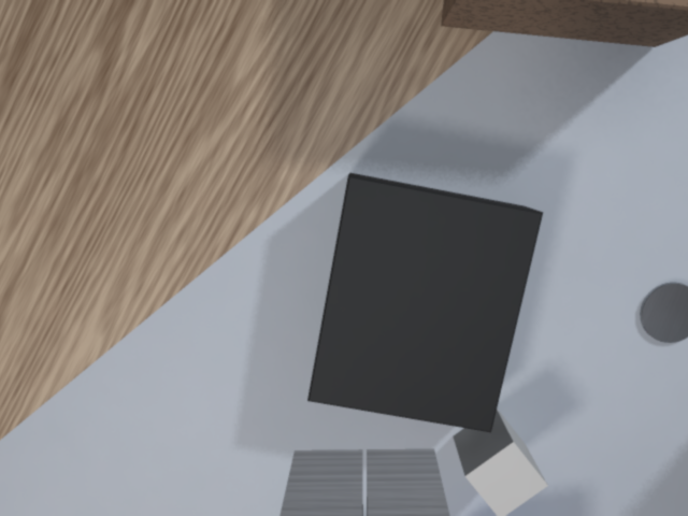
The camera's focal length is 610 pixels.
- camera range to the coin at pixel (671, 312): 23.6 centimetres
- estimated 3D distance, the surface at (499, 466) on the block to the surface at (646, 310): 8.7 centimetres
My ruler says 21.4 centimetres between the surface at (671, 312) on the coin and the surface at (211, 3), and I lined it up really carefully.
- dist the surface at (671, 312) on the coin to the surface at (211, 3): 21.4 centimetres
